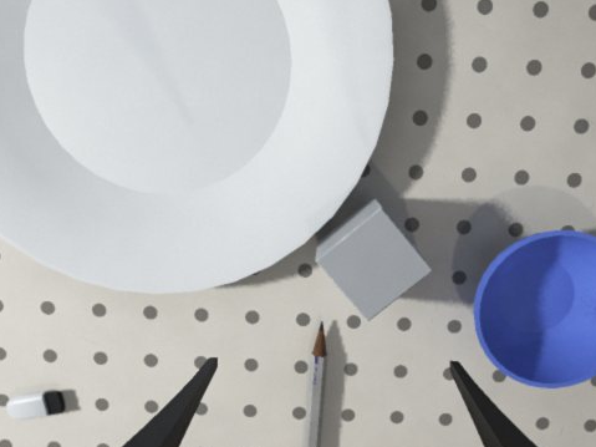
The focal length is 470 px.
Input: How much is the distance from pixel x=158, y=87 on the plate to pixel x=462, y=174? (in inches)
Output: 7.3 inches
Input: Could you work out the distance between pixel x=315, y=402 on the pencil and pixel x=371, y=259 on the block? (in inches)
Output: 4.4 inches
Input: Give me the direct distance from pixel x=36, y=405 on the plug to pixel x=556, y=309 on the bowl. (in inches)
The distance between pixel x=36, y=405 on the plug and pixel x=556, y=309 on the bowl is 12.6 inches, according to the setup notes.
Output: 12.6 inches
